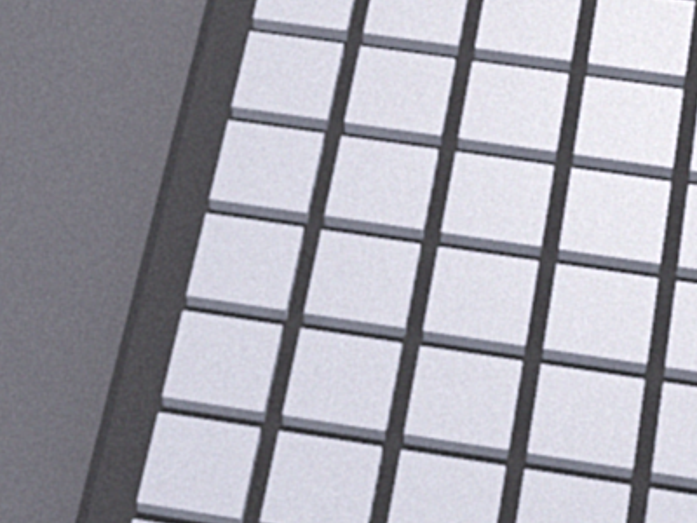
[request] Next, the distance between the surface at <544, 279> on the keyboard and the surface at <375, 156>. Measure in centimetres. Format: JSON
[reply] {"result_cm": 3.5}
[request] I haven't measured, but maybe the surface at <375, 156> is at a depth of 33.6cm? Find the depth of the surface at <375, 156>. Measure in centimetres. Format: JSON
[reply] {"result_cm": 47.4}
